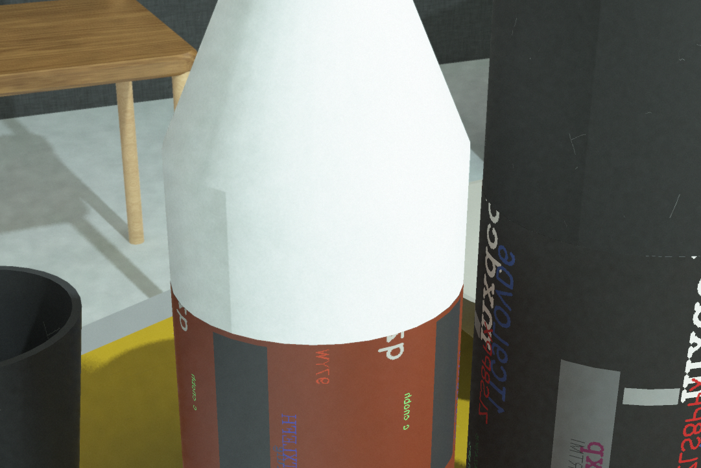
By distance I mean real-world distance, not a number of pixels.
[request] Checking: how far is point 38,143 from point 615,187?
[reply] 244.4cm.
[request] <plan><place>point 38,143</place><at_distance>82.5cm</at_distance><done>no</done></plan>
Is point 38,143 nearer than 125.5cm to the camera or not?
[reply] No.
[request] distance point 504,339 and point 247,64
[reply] 12.4cm.
